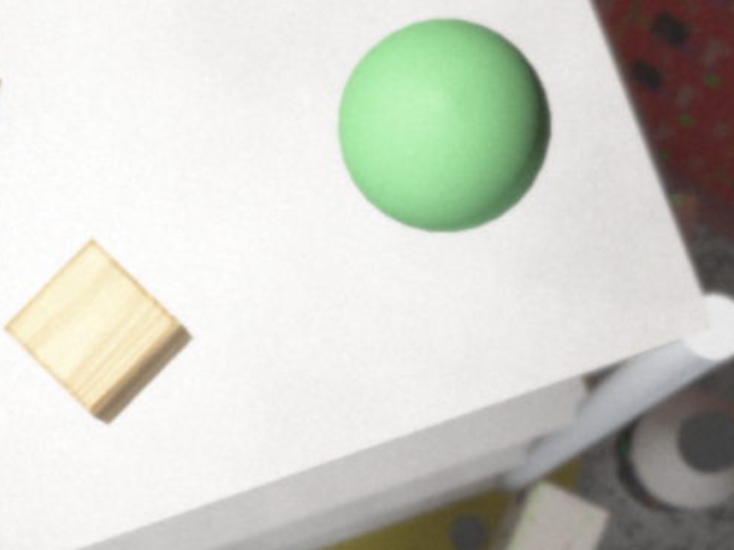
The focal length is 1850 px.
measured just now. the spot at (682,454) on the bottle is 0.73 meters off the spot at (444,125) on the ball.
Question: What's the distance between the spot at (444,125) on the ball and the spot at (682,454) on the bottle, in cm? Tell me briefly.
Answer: 73 cm

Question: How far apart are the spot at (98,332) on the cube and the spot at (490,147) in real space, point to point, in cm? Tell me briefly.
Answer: Straight line: 11 cm.

